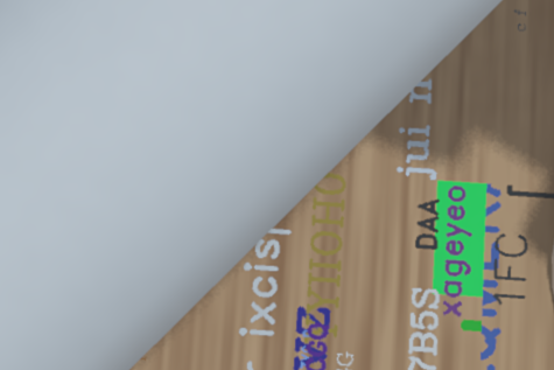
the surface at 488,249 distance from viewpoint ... 22.2 inches.
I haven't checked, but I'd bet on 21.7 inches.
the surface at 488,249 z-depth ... 22.2 inches.
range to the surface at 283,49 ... 11 inches.
